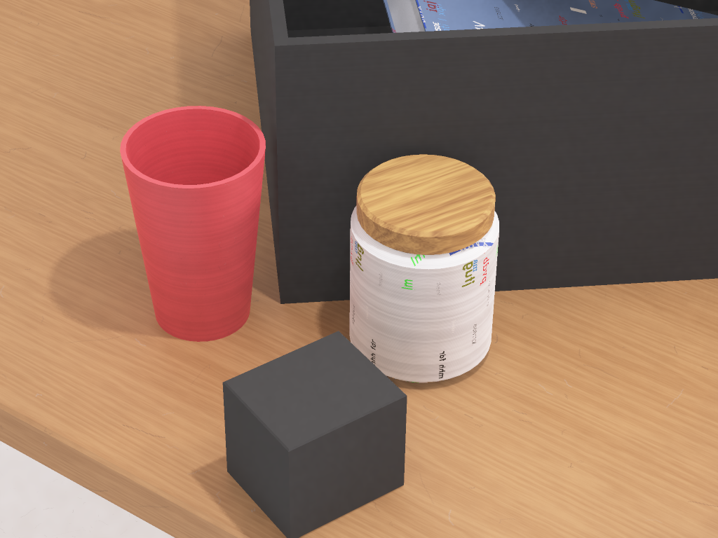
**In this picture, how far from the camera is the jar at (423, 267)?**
91 cm.

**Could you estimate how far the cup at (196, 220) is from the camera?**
92.7 cm.

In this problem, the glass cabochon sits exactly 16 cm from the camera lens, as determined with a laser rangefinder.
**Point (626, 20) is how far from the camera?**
114 cm.

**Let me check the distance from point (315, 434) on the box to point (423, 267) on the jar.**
11.5 cm.

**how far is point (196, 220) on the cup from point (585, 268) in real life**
23.5 cm.

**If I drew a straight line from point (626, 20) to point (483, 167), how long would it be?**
22.2 cm.

